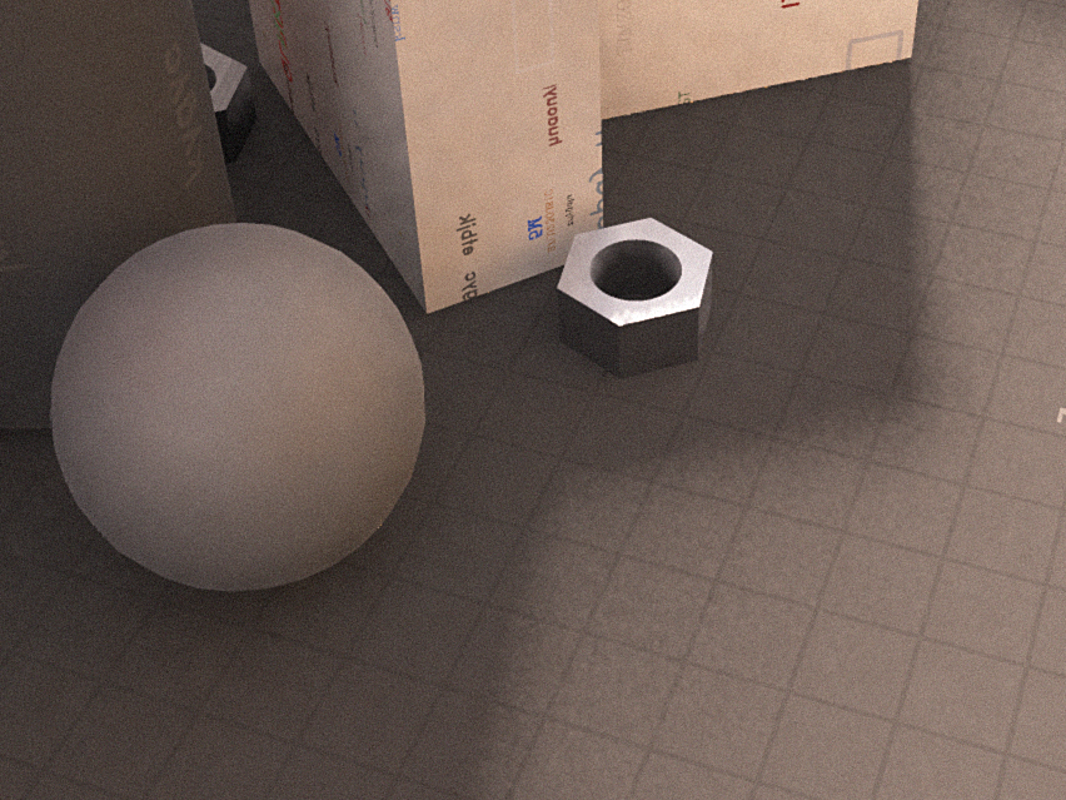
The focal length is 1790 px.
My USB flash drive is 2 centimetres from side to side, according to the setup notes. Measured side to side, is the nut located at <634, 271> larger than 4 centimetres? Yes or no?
No

